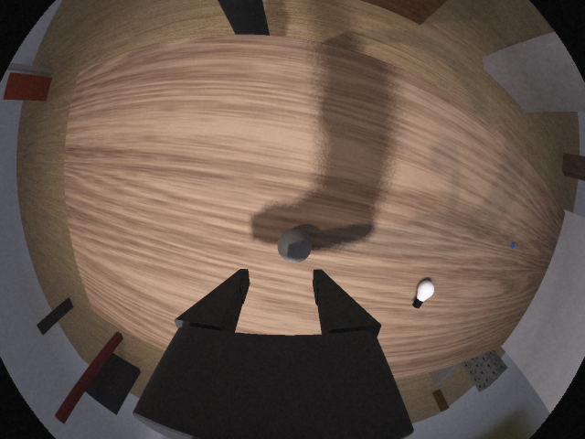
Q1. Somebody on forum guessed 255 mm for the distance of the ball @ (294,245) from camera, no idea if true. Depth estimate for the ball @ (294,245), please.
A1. ~226 mm.

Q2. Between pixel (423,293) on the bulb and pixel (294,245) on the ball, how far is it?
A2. ~236 mm.

